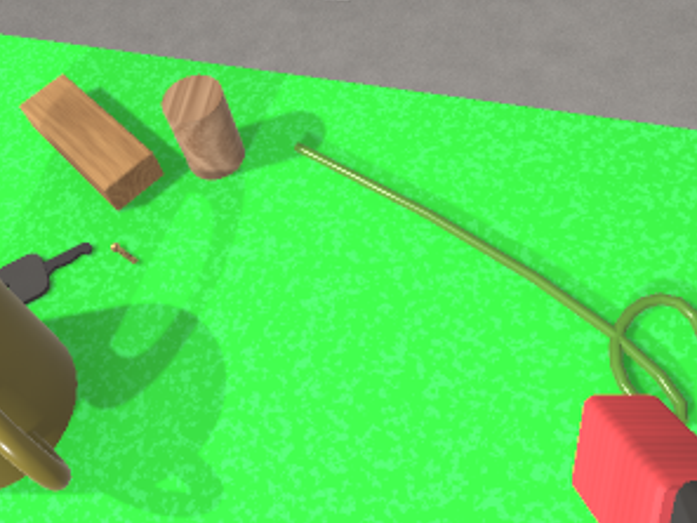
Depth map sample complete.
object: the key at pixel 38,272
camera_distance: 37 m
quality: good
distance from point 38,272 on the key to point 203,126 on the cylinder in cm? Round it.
About 11 cm, straight-line.
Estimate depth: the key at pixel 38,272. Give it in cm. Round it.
Roughly 37 cm. The 37 m figure must have the wrong number or unit.
